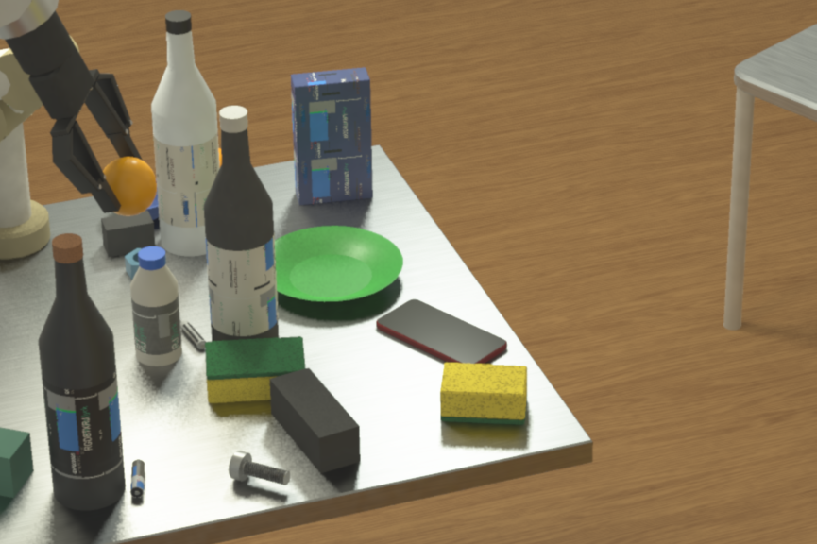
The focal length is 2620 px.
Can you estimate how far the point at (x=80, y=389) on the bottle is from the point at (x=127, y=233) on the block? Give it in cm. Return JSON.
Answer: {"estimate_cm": 53}
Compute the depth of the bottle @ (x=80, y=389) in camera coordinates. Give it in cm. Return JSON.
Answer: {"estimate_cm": 263}
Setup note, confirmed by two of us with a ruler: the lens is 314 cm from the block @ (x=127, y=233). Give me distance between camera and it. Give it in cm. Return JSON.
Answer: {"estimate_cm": 314}
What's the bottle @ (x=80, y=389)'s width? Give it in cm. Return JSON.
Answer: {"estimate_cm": 7}
